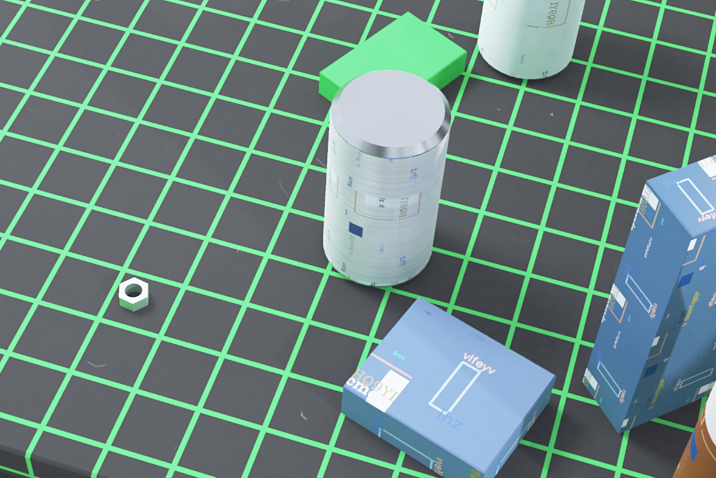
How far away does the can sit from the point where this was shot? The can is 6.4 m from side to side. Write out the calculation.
6.4 m can't be right, so I'll go by the picture.
Real size ≈ 6.4 cm
Endpoints: (327, 169), (441, 186)
Size in the image = √((441 - 327)² + (186 - 169)²) = 115 px
Focal length ≈ 1440 px
Distance = focal length × real size / size in the image = 1440 × 6.4 / 115 = 80.1 cm
